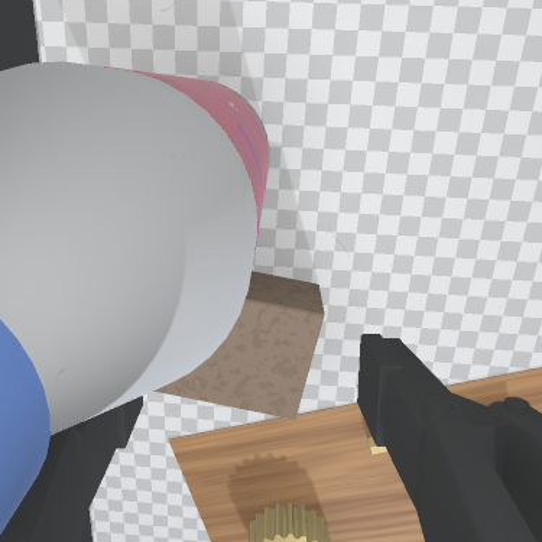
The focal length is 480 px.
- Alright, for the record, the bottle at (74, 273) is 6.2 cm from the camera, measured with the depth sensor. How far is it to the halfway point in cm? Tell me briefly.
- That would be 3.1 cm.
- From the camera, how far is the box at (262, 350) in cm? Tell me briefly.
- The camera is separated from the box at (262, 350) by 24.6 cm.
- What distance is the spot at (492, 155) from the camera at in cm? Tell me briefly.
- The distance between the lens and the spot at (492, 155) is 25.1 cm.
